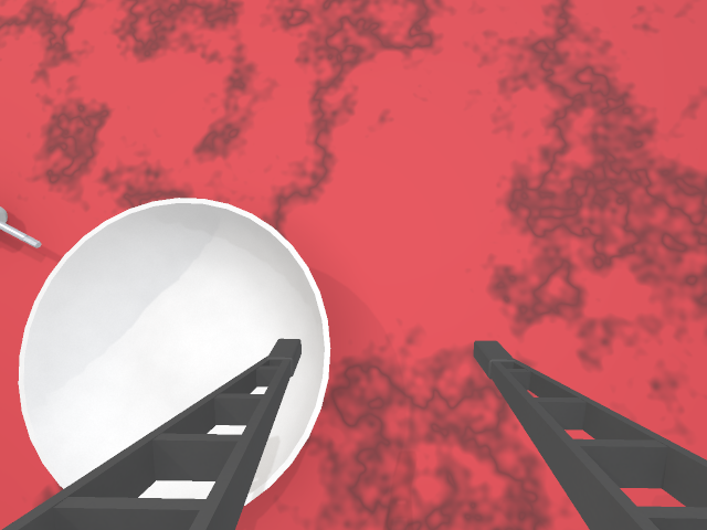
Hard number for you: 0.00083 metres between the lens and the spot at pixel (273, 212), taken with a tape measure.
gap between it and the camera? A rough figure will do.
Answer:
Roughly 0.26 metres. The 0.00083 metres figure must have the wrong number or unit.
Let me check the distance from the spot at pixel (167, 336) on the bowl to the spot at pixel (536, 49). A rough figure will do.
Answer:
Around 0.3 metres.
